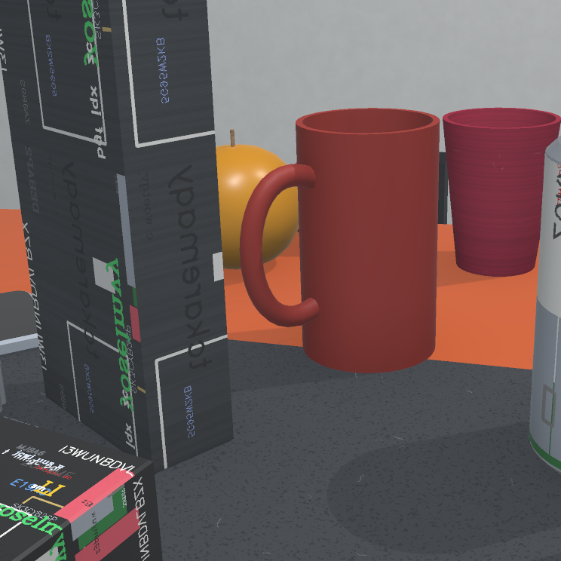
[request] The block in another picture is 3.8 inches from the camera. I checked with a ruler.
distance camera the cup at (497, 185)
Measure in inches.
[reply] approximately 20.9 inches
